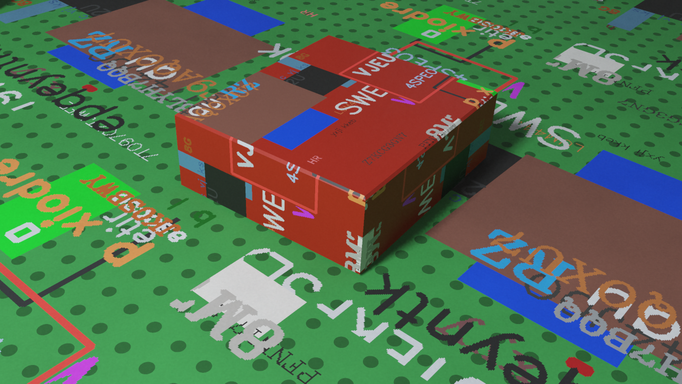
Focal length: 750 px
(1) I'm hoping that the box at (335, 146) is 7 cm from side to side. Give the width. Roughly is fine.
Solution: Just about 8 cm.
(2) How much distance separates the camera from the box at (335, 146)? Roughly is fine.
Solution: It's 22 cm away.
